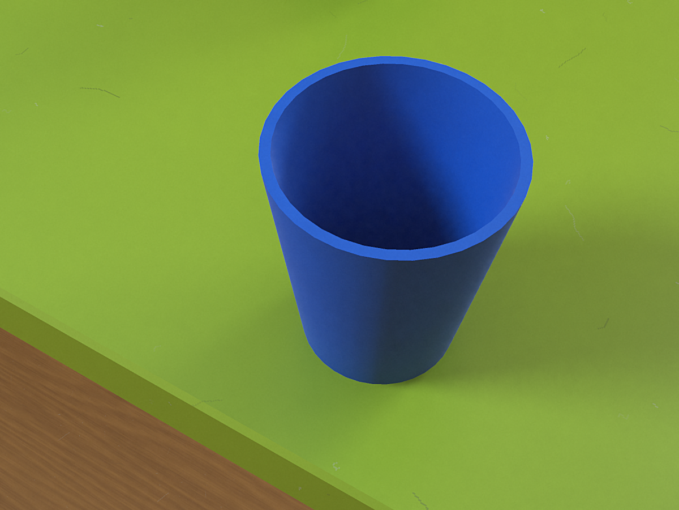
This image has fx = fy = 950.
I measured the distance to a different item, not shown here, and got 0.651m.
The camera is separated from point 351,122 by 0.27m.
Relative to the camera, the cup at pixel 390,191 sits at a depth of 0.291m.
